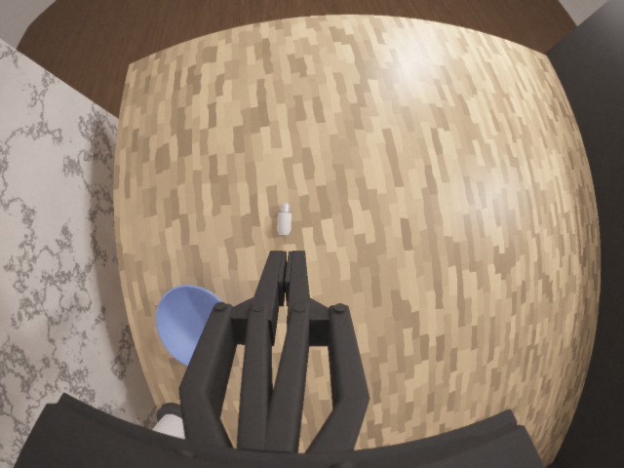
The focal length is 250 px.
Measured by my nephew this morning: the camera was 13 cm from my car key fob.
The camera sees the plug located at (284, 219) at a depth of 34.9 cm.
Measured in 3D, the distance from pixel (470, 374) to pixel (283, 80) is 63.3 cm.
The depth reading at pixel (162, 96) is 37.5 cm.
